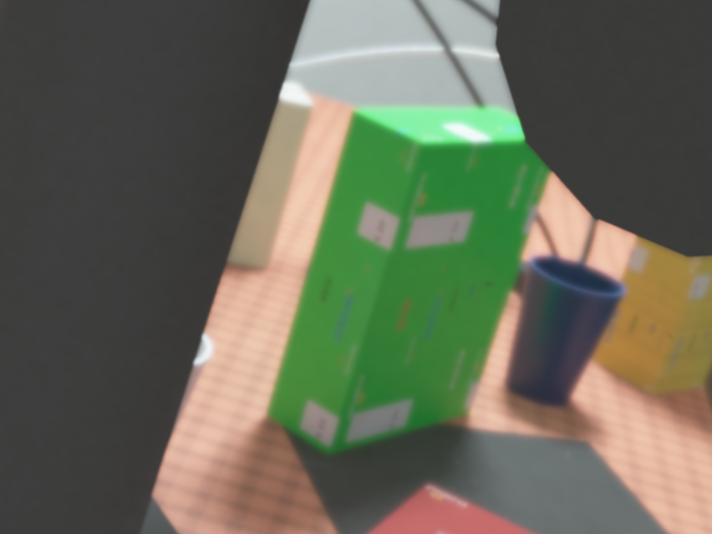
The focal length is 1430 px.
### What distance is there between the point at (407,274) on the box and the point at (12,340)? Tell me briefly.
roughly 0.6 metres

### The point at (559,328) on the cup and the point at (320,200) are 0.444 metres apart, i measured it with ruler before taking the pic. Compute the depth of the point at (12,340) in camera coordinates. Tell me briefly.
That's 0.306 metres.

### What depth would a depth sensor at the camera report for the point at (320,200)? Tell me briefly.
It's 1.457 metres away.

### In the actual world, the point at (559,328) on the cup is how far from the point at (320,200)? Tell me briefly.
It comes to 0.444 metres.

